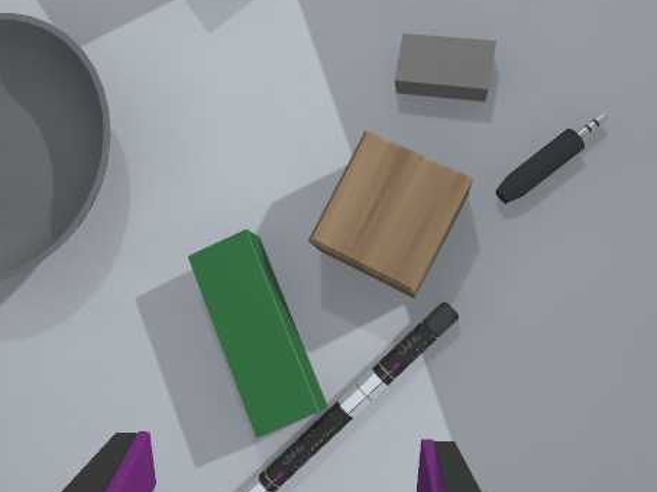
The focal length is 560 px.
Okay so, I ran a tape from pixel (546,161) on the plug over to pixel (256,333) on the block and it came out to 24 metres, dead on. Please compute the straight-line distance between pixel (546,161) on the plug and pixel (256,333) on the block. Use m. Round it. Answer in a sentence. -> I think there's been a mix-up: it looks like 0.13 metres, not 24 metres.
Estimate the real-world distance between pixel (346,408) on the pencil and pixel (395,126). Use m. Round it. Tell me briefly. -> Looks like 0.12 metres.
